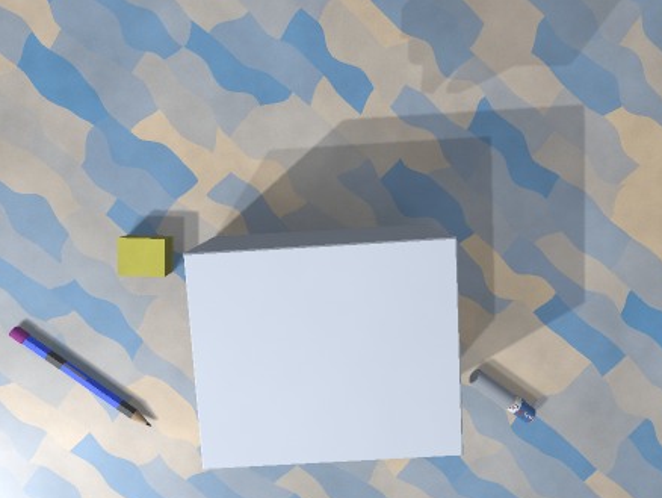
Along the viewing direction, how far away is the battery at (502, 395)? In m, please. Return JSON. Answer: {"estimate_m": 0.324}
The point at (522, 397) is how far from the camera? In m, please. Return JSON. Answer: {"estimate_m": 0.335}
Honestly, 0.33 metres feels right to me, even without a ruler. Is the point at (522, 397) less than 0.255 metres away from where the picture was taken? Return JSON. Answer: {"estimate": false}
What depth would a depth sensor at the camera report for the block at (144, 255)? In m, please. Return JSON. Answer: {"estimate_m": 0.299}
